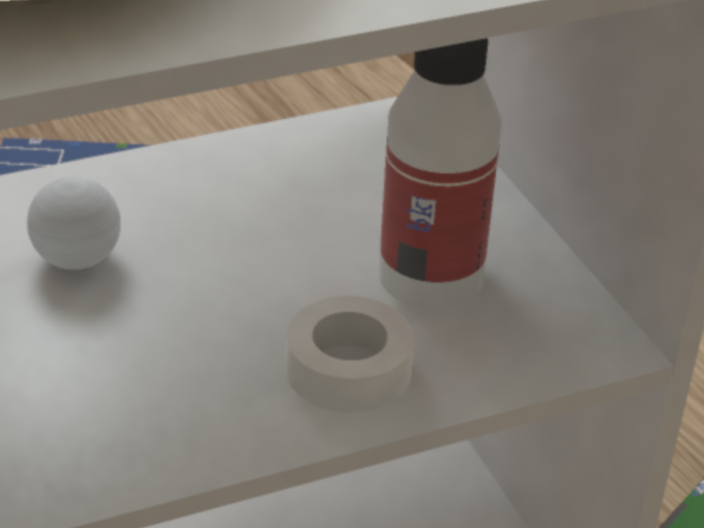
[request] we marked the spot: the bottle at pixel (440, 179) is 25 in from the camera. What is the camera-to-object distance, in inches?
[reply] 25 in
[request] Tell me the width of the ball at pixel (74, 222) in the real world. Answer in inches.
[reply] roughly 1.6 in
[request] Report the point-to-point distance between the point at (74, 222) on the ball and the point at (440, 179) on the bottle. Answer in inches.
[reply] roughly 6.4 in
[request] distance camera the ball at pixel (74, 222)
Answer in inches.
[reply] roughly 26.4 in
